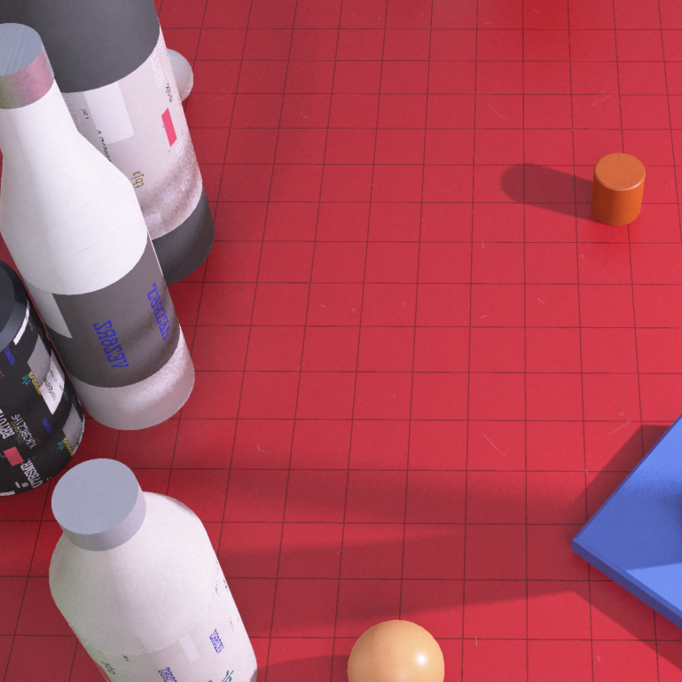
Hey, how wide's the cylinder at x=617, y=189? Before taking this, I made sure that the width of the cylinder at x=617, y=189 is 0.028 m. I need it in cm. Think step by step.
Physical span = 2.8 cm (your figure)
So the width is 2.8 cm.
